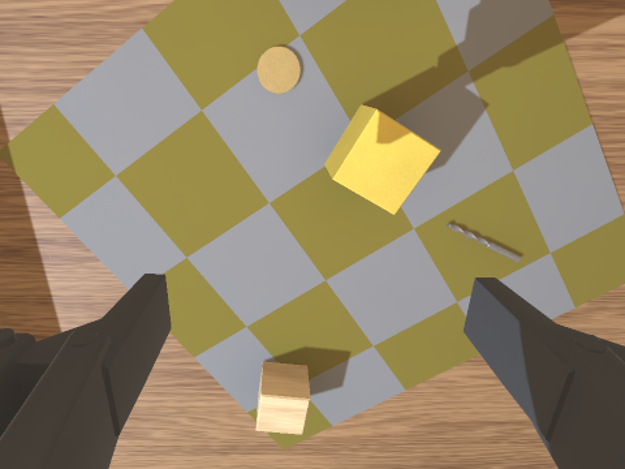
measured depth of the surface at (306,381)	0.232 m
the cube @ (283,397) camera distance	0.217 m
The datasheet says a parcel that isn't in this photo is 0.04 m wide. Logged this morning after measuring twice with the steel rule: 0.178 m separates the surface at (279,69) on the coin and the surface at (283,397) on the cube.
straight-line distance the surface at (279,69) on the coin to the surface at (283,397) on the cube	0.178 m
